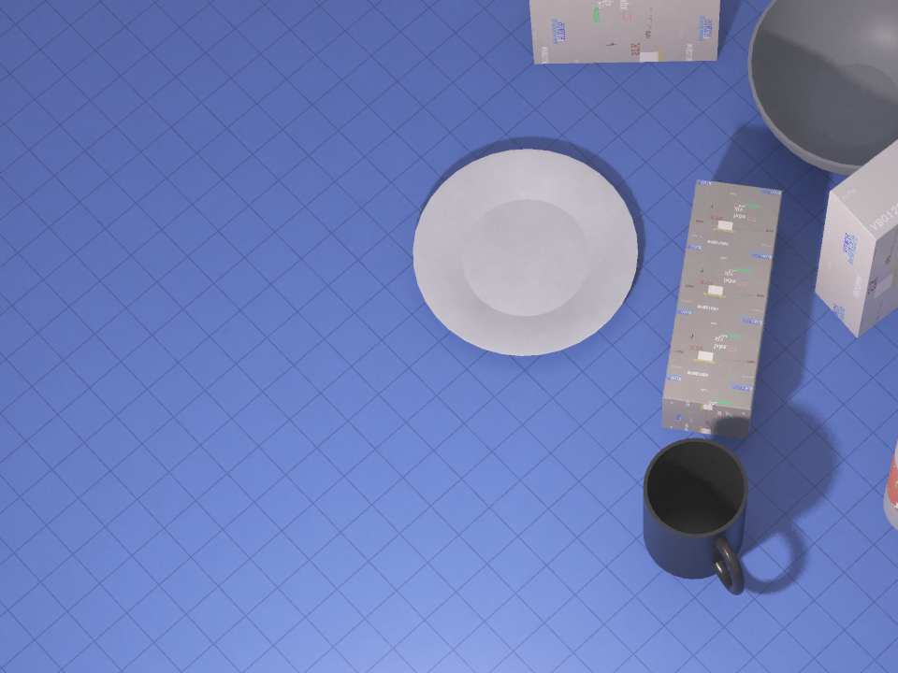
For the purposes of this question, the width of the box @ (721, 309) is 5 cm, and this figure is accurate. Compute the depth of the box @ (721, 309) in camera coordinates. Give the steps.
Real size ≈ 5.0 cm (your figure)
Edges: (677, 302), (765, 315)
Size in the image = √((765 − 677)² + (315 − 302)²) = 89 px
Focal length ≈ 2890 px
Distance from the camera = focal length × real size / size in the image = 2890 × 5.0 / 89 = 162.4 cm
